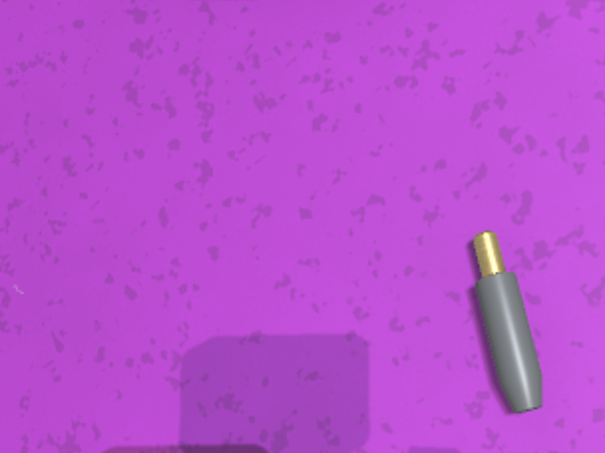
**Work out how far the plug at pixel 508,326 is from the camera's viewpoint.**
about 0.192 metres

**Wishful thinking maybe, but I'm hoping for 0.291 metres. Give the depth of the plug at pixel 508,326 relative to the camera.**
about 0.192 metres

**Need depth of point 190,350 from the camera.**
about 0.243 metres

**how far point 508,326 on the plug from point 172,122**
about 0.115 metres

